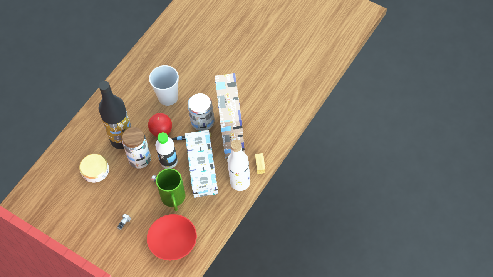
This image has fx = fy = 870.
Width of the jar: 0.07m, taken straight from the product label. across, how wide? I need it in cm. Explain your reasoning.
Actual size ≈ 7.0 cm (as stated)
Answer: 7.0 cm
